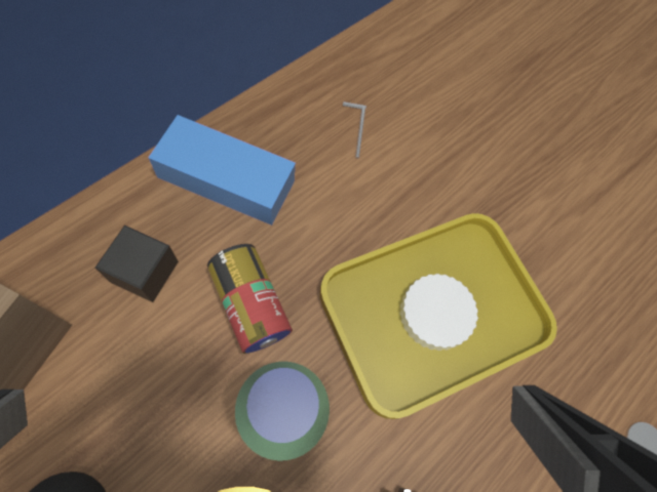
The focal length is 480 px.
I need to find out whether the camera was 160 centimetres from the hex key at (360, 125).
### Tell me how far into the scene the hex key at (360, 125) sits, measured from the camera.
37.6 centimetres

